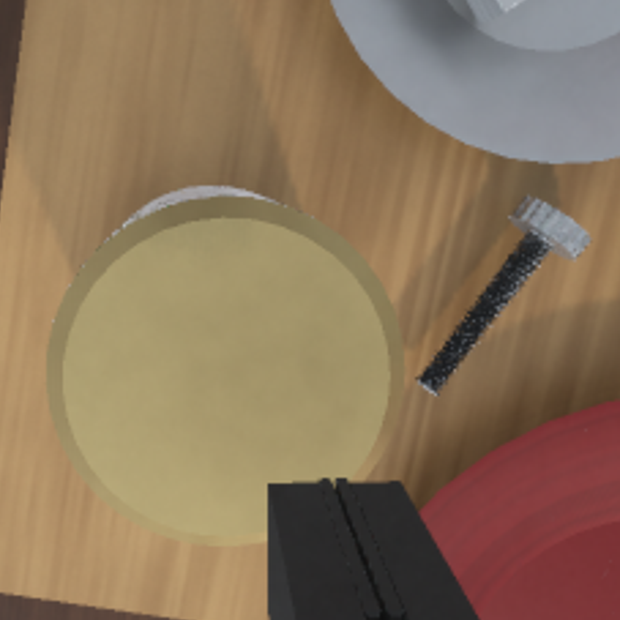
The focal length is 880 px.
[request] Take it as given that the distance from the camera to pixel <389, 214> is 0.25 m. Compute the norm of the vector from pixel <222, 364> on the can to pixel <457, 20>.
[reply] Approx. 0.133 m
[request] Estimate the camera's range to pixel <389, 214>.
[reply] 0.25 m
